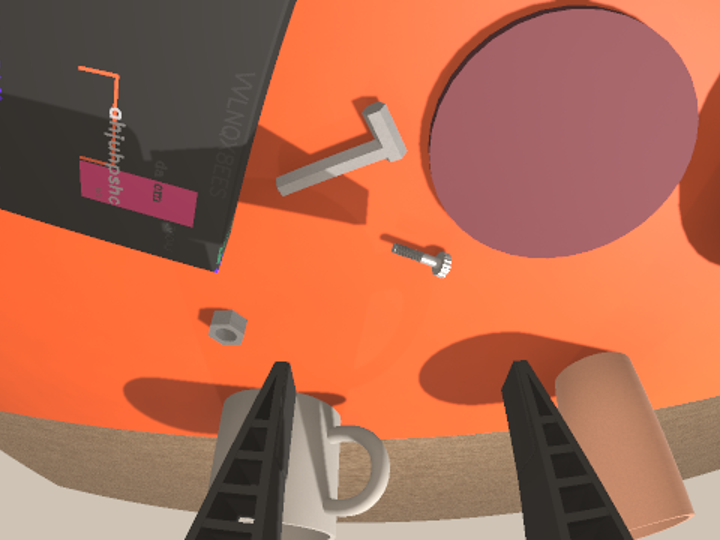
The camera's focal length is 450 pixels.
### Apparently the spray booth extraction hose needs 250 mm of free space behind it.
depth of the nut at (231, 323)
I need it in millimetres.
The nut at (231, 323) sits about 194 mm away.

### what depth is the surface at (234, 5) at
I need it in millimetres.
85 mm, roughly.

